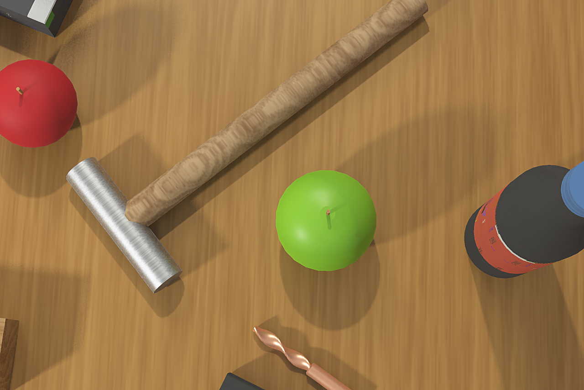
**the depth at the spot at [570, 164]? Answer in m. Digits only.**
0.756

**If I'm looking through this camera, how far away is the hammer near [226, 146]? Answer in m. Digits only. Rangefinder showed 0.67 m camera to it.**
0.67

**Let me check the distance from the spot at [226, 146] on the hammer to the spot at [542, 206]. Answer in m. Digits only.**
0.236

